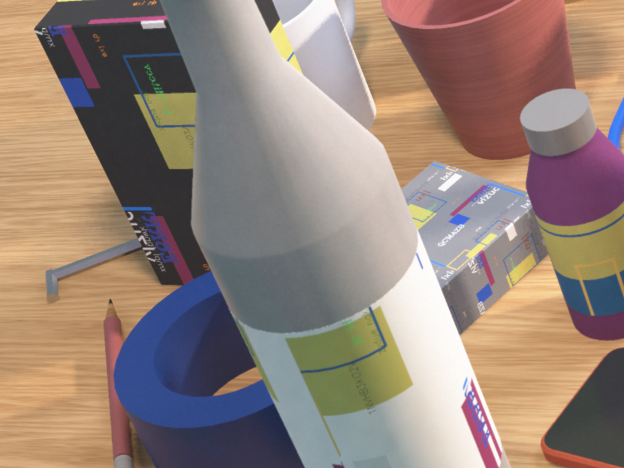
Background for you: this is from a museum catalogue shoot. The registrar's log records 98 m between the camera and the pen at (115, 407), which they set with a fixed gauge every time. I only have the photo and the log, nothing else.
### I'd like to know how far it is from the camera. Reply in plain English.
98 m can't be right. It looks like about 98 centimetres.

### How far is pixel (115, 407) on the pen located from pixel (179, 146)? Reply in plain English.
About 13 centimetres apart.

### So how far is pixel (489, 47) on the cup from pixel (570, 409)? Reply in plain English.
Somewhere around 21 centimetres.

